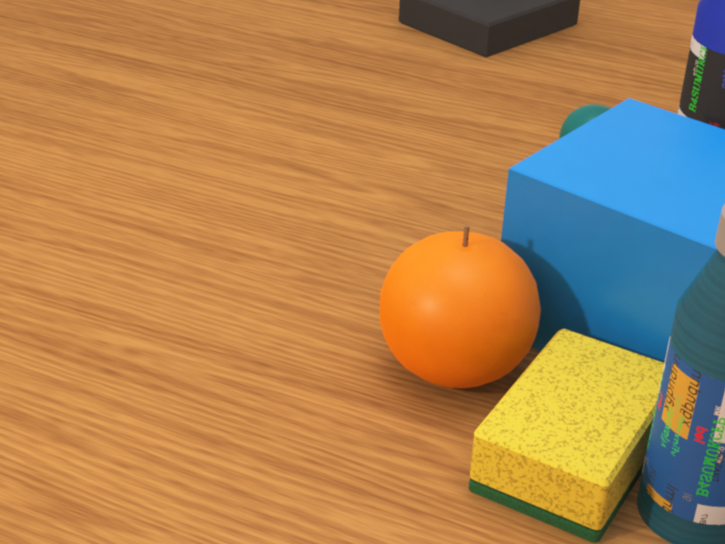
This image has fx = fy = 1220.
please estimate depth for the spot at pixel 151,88 Around 85.4 centimetres
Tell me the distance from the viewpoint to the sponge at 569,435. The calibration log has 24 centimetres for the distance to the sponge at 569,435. 24 centimetres
